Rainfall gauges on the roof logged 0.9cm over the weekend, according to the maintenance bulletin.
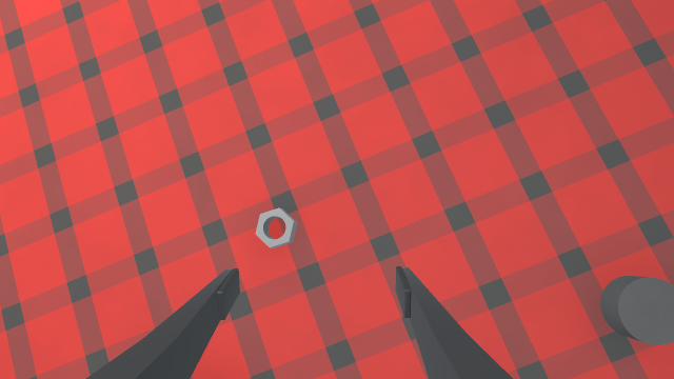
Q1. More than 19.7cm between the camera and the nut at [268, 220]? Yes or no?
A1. yes

